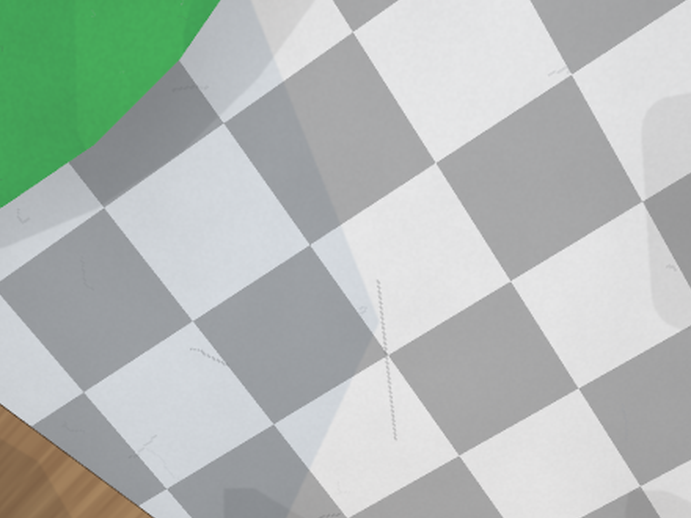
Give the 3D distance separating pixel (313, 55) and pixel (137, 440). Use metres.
0.08 m
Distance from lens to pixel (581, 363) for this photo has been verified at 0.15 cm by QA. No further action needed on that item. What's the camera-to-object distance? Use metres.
That 0.15 cm doesn't fit this picture. I'd estimate 0.154 m.
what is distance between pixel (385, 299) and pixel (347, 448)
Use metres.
0.032 m
